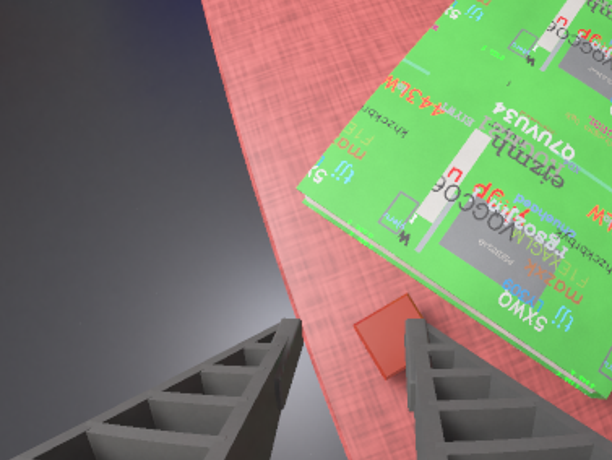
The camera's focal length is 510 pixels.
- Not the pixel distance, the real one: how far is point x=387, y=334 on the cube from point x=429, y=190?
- 67 millimetres.
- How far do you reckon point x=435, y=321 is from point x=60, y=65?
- 1292 millimetres.
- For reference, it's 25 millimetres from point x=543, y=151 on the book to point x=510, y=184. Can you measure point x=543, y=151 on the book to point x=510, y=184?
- 25 millimetres.
